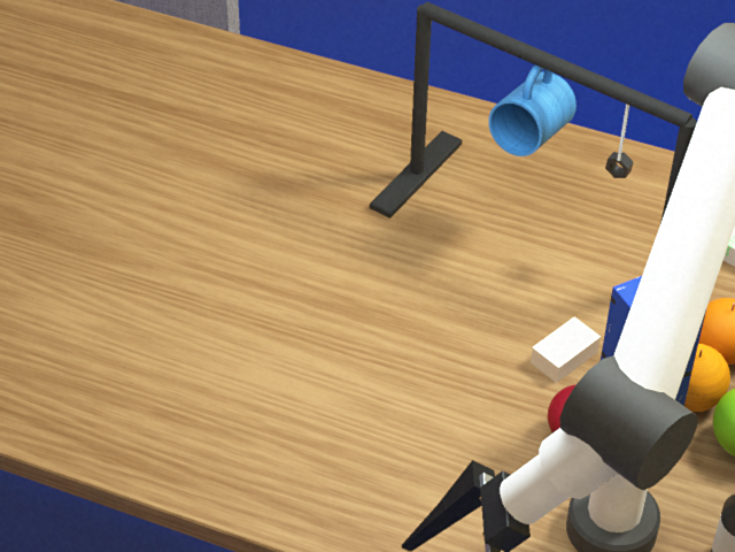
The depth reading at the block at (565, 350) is 6.2 feet.
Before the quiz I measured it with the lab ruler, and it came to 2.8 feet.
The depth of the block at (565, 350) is 2.8 feet.
